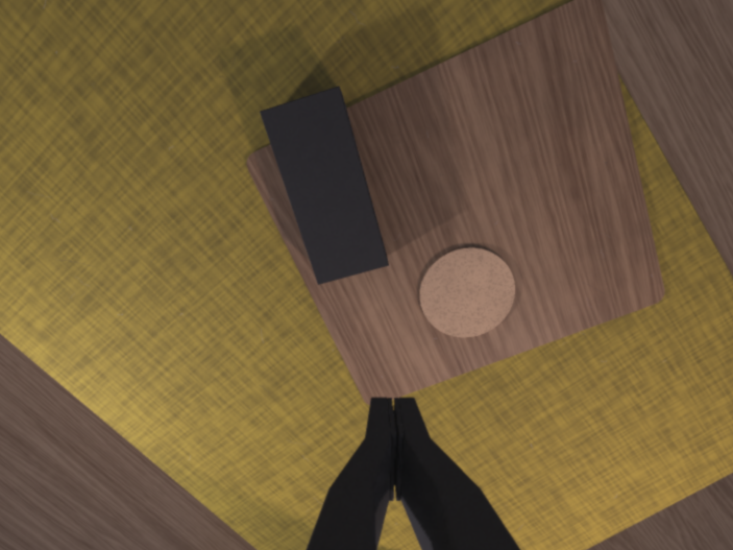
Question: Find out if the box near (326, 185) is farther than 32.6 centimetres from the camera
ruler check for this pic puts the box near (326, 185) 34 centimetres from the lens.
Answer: Yes

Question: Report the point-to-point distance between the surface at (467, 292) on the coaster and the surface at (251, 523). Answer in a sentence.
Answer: In the real scene, the surface at (467, 292) on the coaster and the surface at (251, 523) are separated by 43.8 centimetres, point to point.

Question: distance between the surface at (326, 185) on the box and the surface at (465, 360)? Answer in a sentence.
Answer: From the surface at (326, 185) on the box to the surface at (465, 360) it is 25.7 centimetres.

